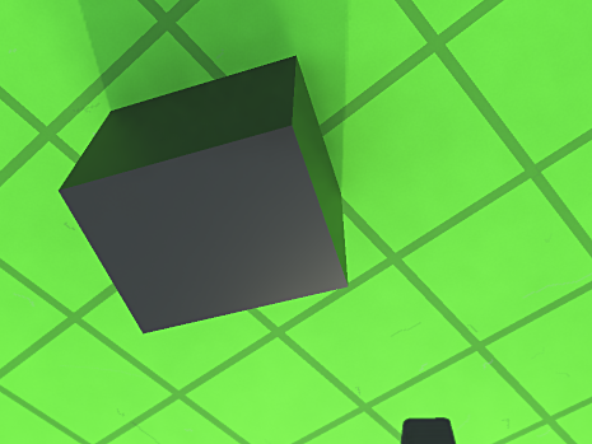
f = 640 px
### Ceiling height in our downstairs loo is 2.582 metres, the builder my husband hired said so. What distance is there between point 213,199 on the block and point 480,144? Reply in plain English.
The Euclidean distance from point 213,199 on the block to point 480,144 measures 0.094 metres.

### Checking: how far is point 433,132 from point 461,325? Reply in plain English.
From point 433,132 to point 461,325 it is 0.085 metres.

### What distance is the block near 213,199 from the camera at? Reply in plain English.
The range from the camera to the block near 213,199 is 0.161 metres.

